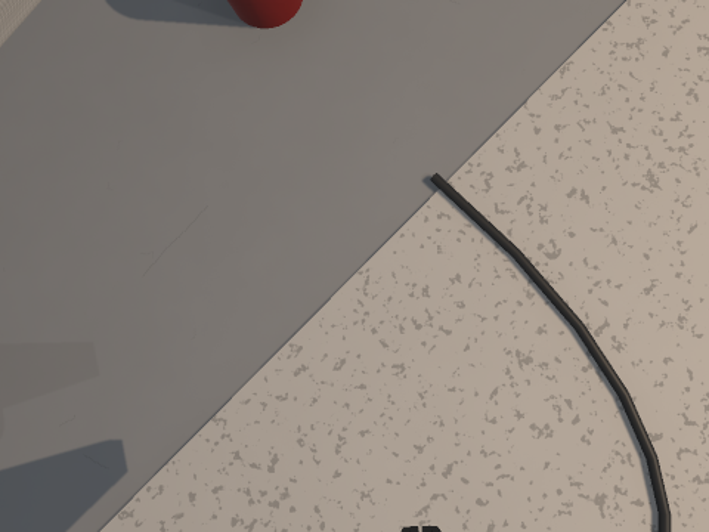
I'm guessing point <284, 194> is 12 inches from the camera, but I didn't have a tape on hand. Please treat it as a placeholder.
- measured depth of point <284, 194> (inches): 14
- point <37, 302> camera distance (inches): 14
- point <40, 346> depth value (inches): 14
